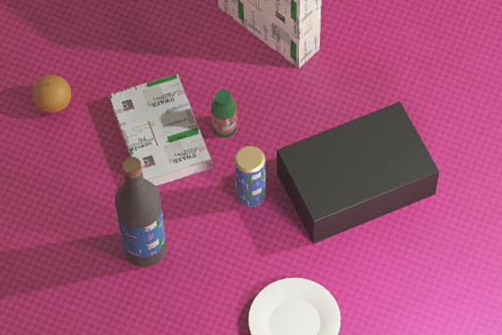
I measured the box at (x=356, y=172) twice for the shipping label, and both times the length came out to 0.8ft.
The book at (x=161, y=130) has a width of 0.4ft.
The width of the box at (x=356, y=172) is 0.6ft.
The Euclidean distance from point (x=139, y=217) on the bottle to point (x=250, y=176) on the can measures 0.7ft.
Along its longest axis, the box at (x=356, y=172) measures 0.8ft.
